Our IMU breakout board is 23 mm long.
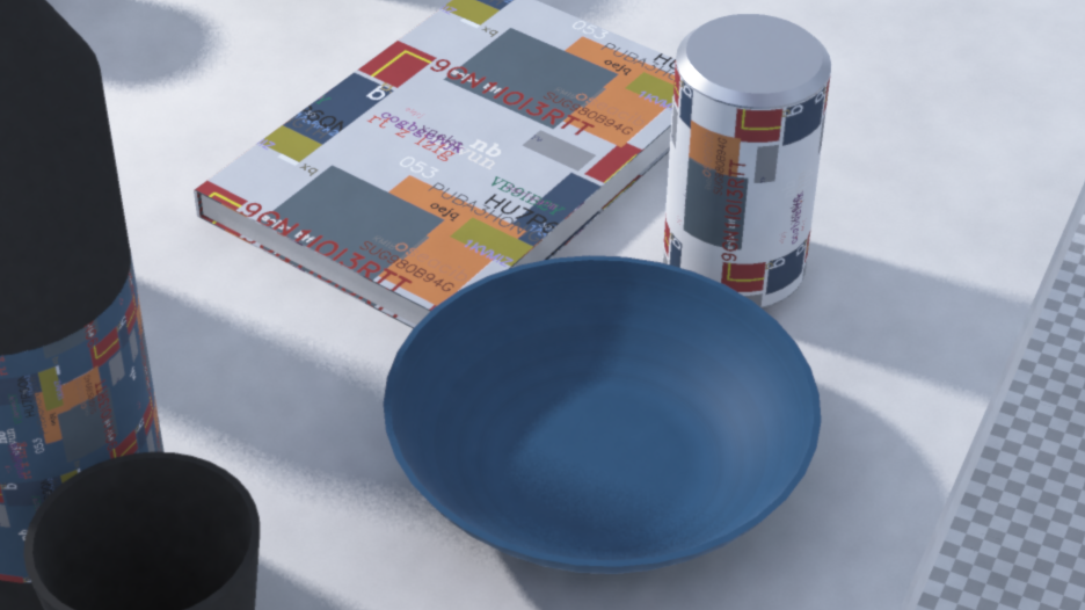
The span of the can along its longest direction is 120 mm.
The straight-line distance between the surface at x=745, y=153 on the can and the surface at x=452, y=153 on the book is 177 mm.
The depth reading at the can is 868 mm.
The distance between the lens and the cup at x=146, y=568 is 761 mm.
